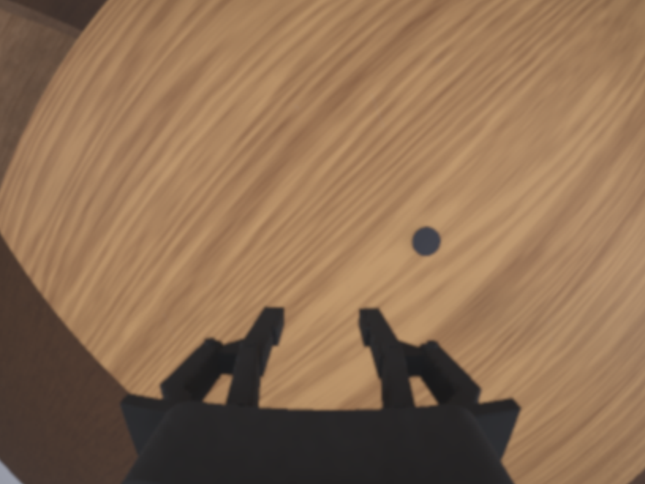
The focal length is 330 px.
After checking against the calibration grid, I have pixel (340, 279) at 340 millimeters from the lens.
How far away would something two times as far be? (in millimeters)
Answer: That comes to 680 millimeters.
